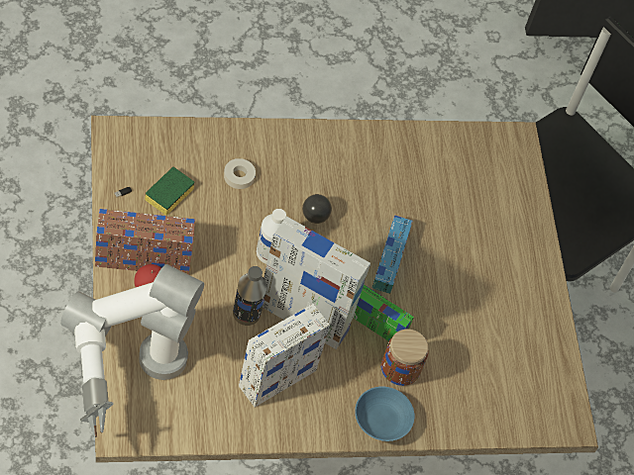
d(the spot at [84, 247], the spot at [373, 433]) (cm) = 153
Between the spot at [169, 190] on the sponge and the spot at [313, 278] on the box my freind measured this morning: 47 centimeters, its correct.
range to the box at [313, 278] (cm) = 327
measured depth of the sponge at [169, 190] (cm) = 356
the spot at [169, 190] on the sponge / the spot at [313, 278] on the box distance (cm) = 47
